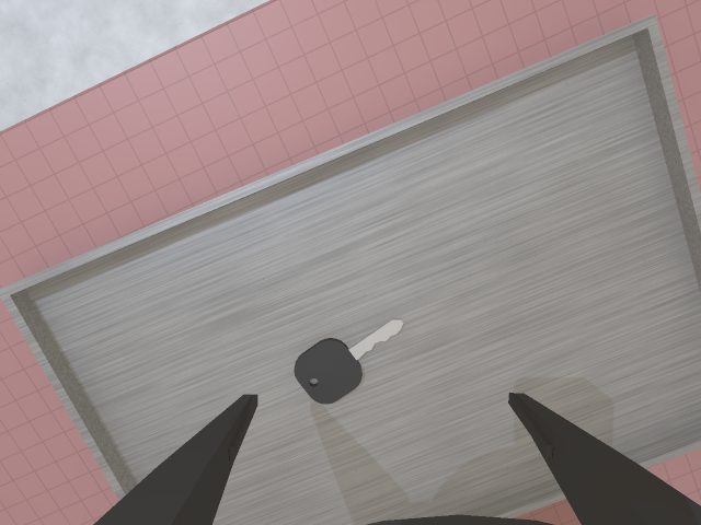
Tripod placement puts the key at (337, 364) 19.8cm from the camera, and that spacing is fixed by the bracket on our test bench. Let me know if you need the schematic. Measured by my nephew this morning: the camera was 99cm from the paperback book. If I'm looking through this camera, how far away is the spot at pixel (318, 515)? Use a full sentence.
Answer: Relative to the camera, the spot at pixel (318, 515) sits at a depth of 21.5cm.
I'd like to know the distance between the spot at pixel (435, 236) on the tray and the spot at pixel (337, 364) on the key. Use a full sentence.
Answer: Measured point to point, the spot at pixel (435, 236) on the tray and the spot at pixel (337, 364) on the key are 7cm apart.
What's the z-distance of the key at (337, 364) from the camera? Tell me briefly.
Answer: The scene depth at the key at (337, 364) is 19.8cm.
